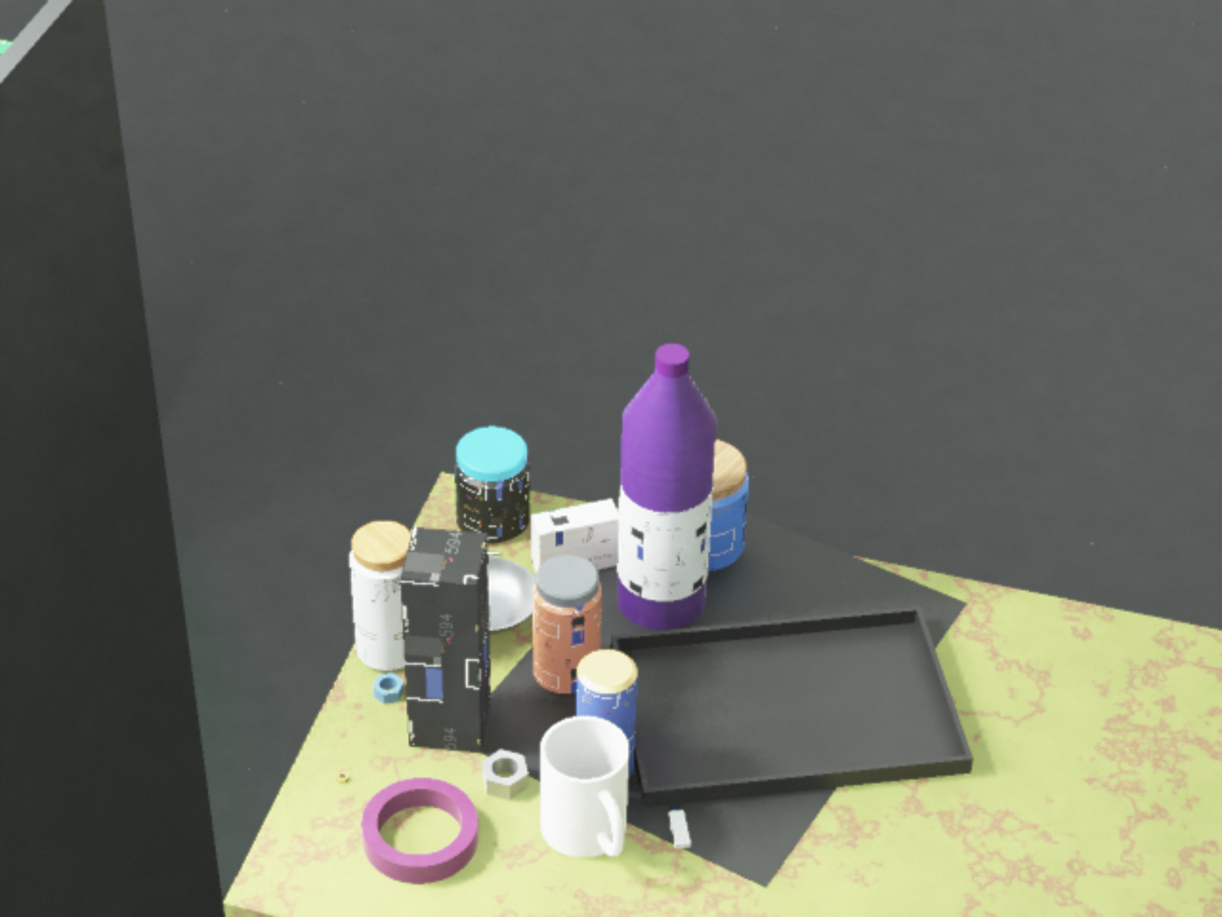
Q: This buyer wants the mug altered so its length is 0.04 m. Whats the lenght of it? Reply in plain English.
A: Along its longest axis, the mug measures 0.12 m.
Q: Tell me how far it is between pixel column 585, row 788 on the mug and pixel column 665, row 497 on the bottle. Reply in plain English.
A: Measured in 3D, the distance from pixel column 585, row 788 on the mug to pixel column 665, row 497 on the bottle is 0.31 m.
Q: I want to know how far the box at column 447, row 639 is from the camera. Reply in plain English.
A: The camera sees the box at column 447, row 639 at a depth of 2.2 m.
